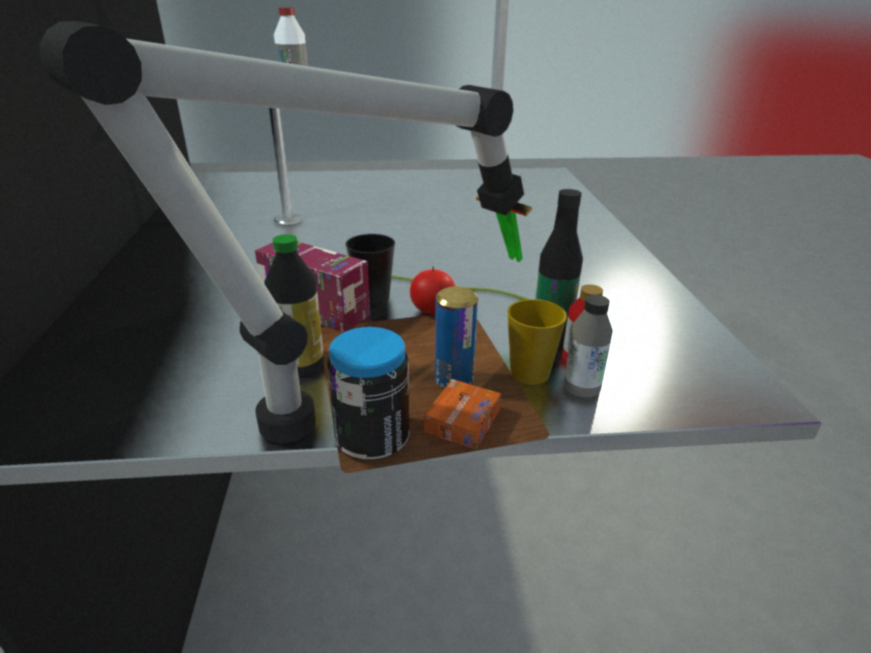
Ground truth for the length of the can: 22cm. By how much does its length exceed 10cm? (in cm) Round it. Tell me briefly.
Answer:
Going by the figure you gave, it's 12cm.
